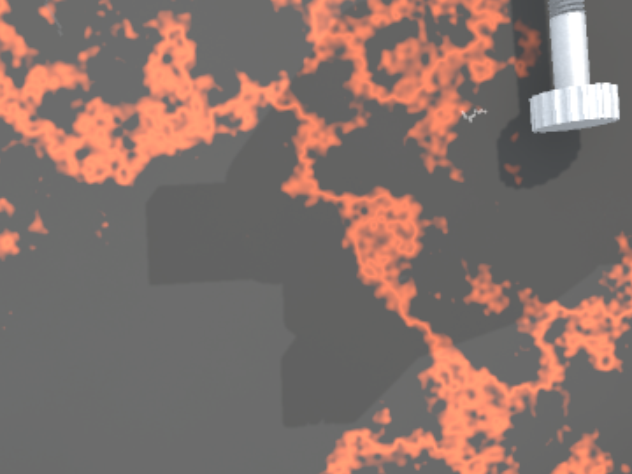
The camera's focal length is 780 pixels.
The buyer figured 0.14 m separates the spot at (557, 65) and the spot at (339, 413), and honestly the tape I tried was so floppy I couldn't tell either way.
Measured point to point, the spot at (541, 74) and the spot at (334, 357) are 0.09 m apart.
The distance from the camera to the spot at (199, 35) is 0.19 m.
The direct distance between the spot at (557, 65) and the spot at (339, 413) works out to 0.1 m.
